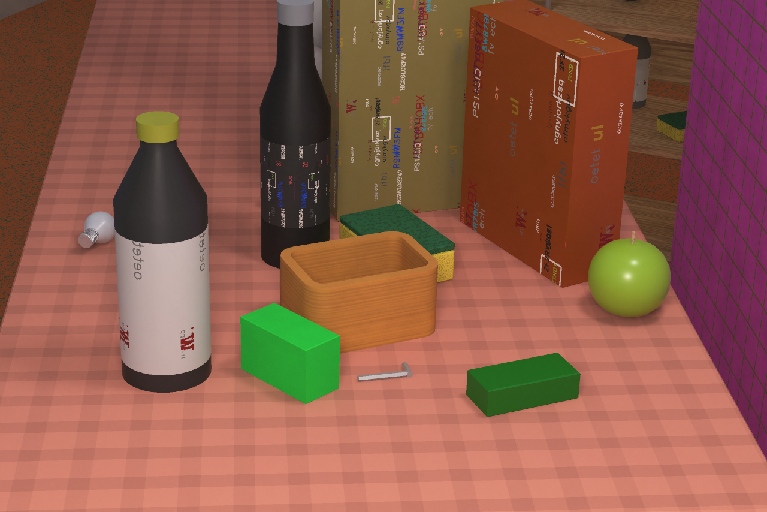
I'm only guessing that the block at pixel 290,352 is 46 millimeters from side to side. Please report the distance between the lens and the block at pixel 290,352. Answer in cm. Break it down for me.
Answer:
Real size ≈ 5.6 cm
Edges: (273, 385), (306, 319)
Size in pixels = √((306 − 273)² + (385 − 319)²) = 74 px
Focal length ≈ 1580 px
Depth = focal length × real size ÷ size in pixels = 1580 × 5.6 ÷ 74 = 119.6 cm
